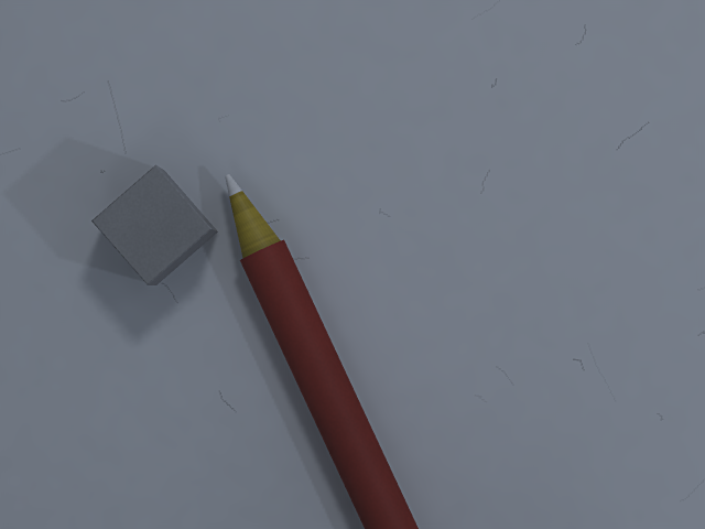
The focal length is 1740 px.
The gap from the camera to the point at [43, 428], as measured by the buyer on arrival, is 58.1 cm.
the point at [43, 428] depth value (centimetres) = 58.1
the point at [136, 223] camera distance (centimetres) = 55.5
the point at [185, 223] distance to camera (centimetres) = 55.5
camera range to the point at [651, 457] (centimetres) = 58.1
